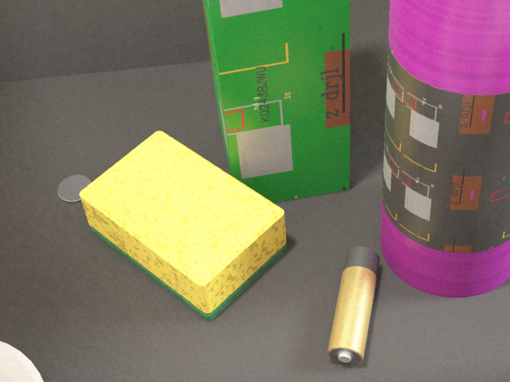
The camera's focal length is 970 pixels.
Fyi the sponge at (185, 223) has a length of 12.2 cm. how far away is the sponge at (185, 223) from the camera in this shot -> 60.7 cm
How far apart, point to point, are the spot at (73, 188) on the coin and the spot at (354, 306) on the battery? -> 22.7 cm
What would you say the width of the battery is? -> 2 cm
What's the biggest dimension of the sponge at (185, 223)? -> 12.2 cm
